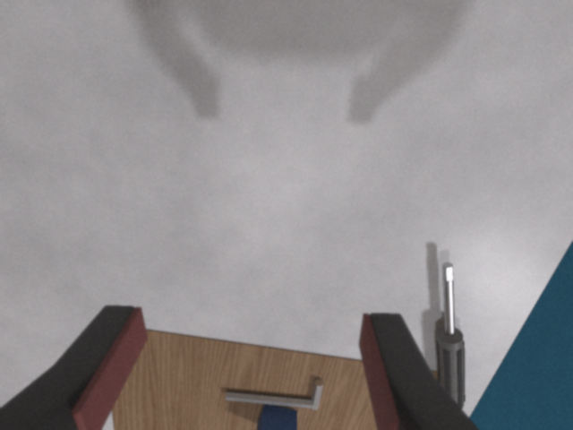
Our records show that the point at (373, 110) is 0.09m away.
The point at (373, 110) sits 0.09m from the camera.
